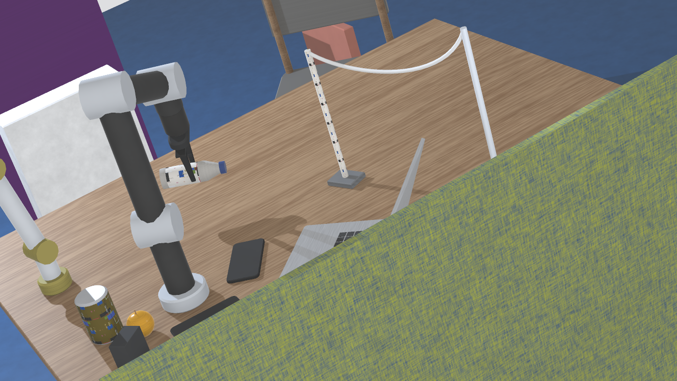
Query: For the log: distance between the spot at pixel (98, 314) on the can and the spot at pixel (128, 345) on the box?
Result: About 0.14 m, straight-line.
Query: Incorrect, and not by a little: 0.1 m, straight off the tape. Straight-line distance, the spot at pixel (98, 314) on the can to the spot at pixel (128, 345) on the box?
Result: You said it's 0.1 m.
